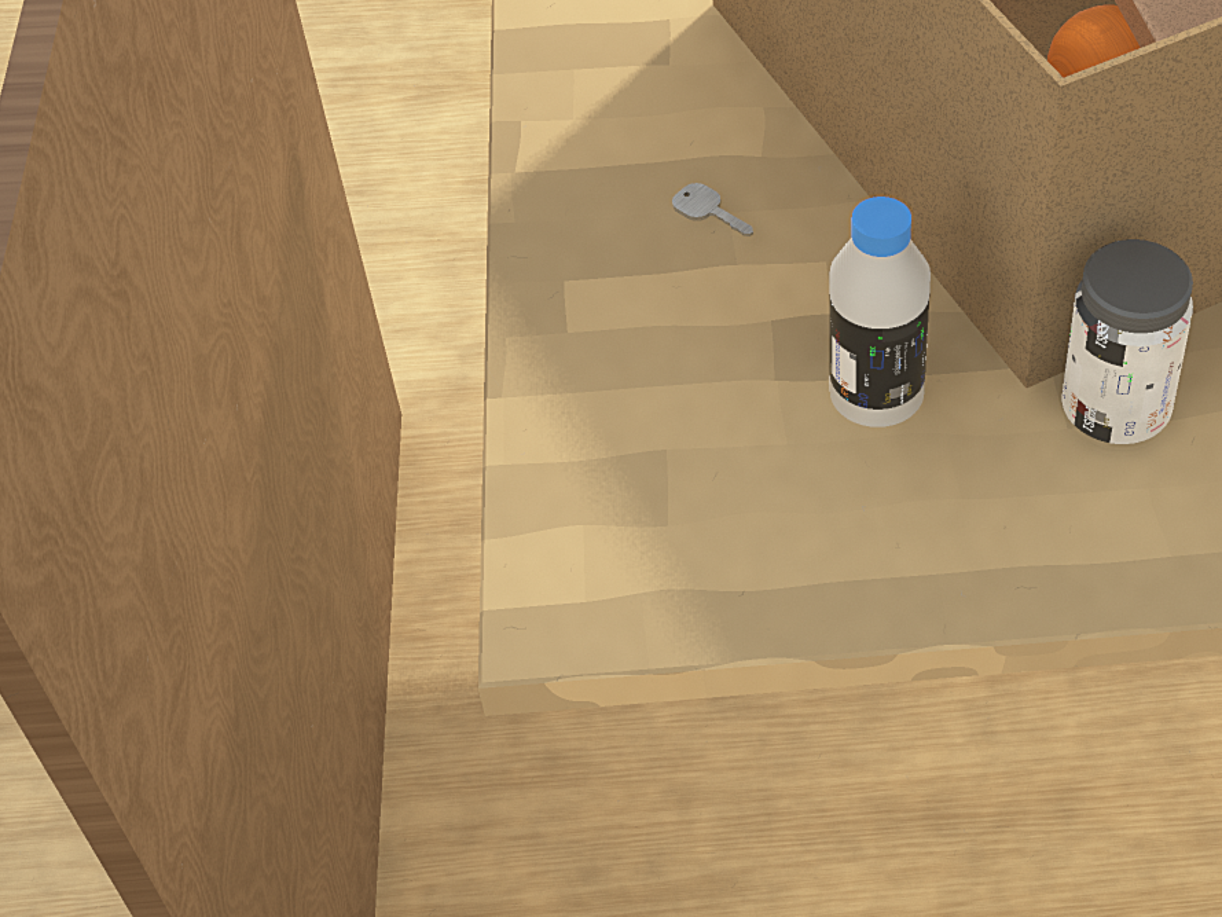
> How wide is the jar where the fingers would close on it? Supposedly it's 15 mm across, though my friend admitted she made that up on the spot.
Just about 60 mm.
